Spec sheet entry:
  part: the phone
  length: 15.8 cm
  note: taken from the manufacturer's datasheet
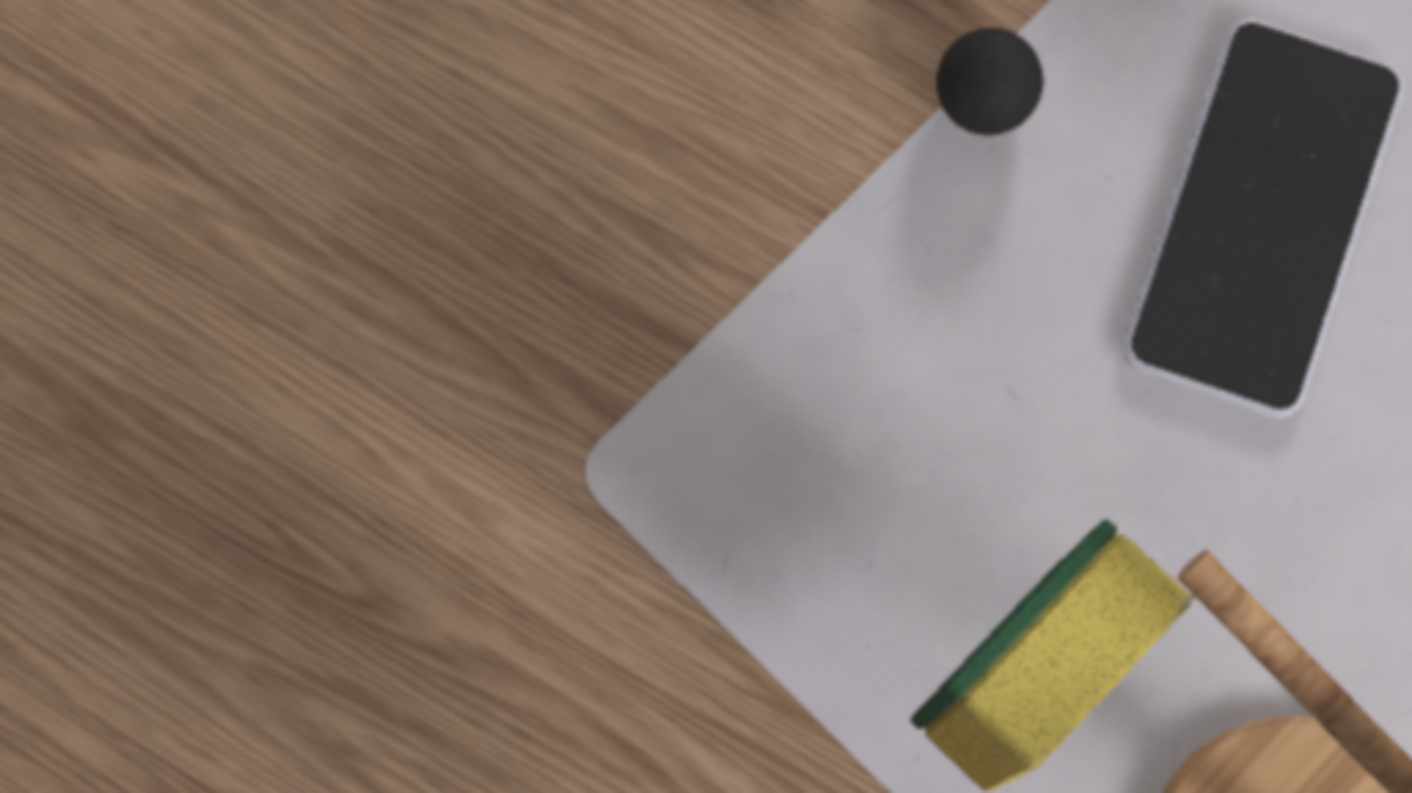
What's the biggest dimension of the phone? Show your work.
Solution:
True span ≈ 15.8 cm (as stated)
So the length is 15.8 cm.
